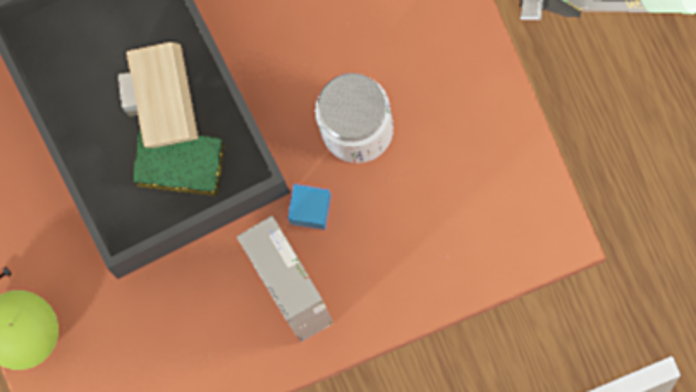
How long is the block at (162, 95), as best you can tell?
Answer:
approx. 0.1 metres
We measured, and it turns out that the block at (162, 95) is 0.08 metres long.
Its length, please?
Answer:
0.08 metres
